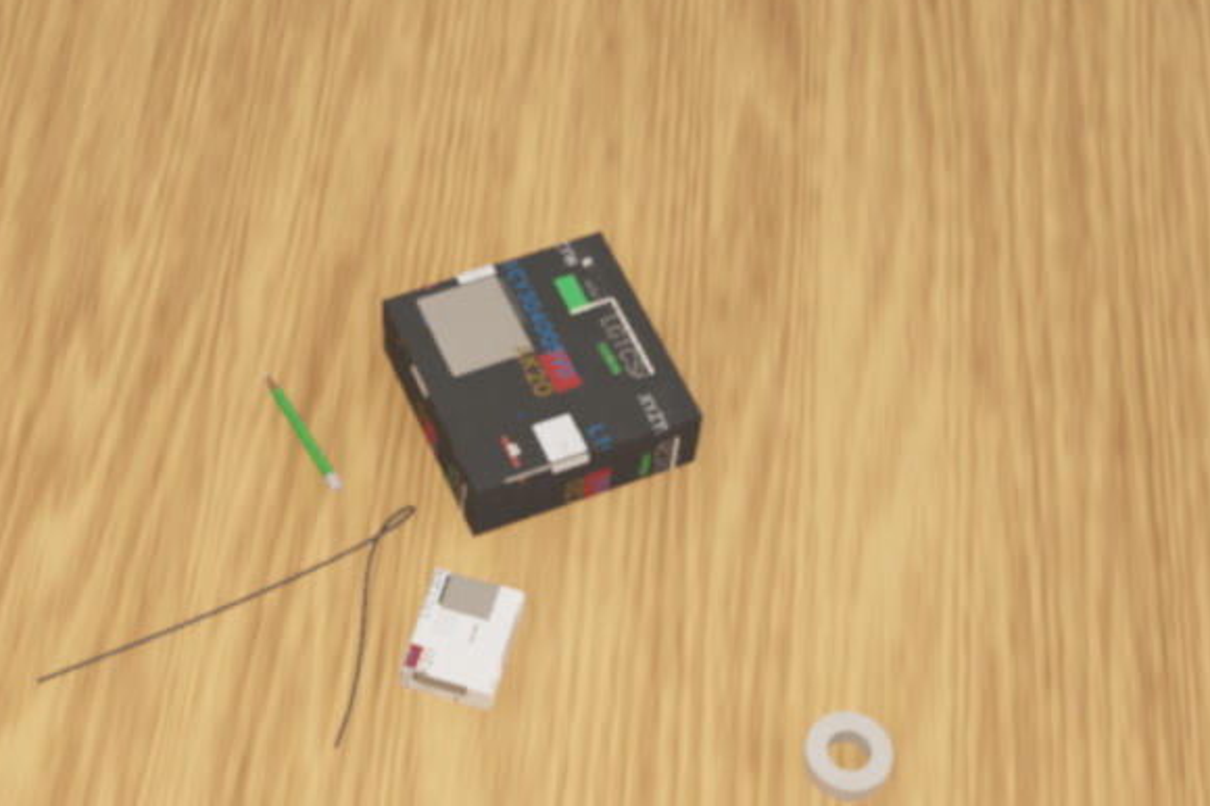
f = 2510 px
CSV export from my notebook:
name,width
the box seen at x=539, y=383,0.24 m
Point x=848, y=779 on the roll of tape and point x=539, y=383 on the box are 0.45 m apart.
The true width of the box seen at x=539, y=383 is 0.24 m.
